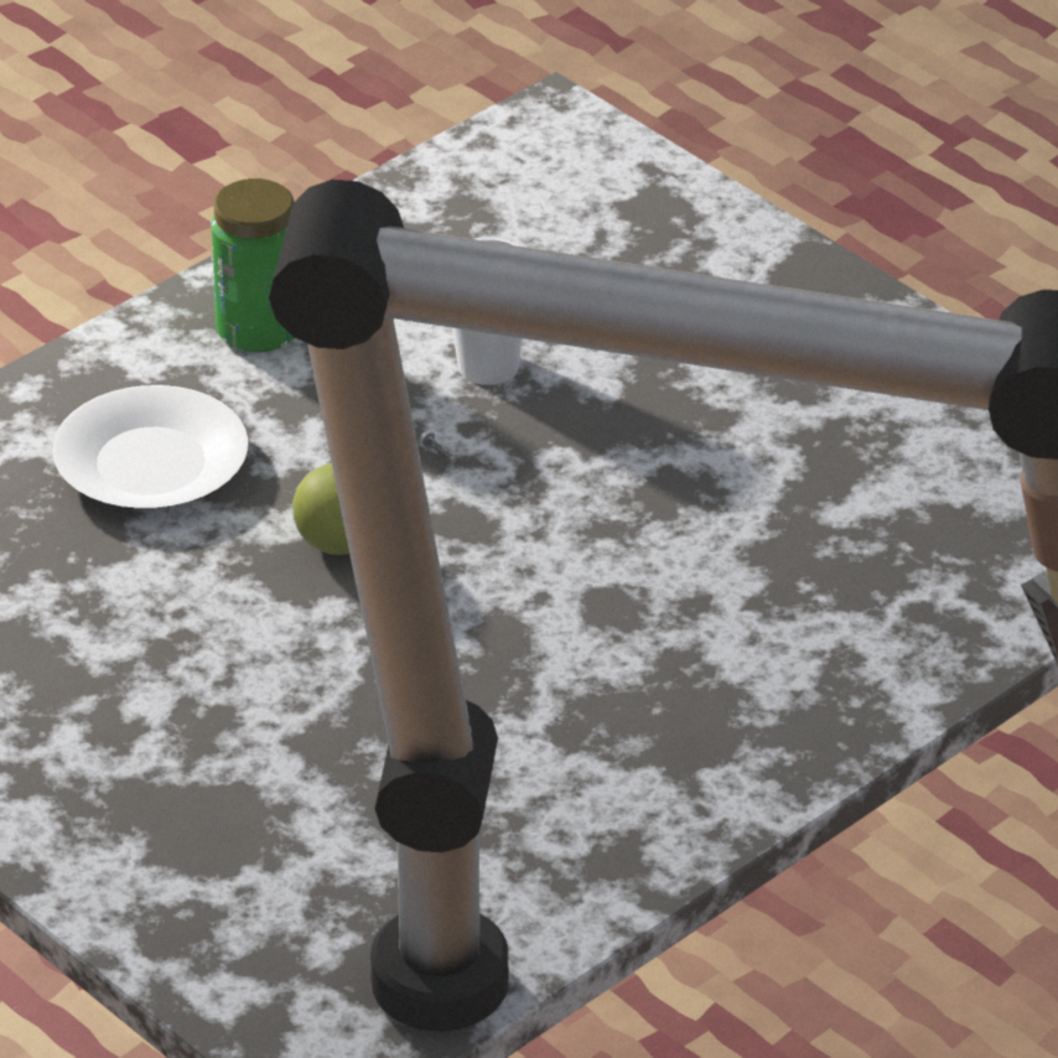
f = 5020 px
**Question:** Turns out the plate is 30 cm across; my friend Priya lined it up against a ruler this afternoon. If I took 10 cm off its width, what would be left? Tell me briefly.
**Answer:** That would be 20 cm.

